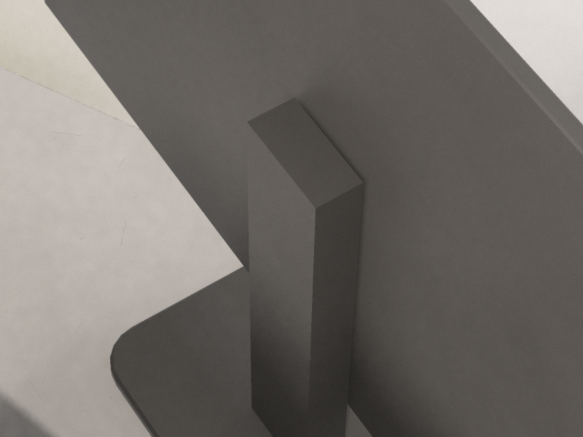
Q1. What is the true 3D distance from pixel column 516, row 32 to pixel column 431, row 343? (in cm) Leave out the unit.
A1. 120

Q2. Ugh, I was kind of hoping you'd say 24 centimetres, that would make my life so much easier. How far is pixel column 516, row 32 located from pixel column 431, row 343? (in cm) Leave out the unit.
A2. 120

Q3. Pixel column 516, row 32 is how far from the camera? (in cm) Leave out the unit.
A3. 202.5

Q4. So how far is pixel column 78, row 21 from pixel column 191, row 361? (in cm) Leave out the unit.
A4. 20.7

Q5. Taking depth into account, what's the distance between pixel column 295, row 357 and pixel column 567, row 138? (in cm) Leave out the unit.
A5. 33.3

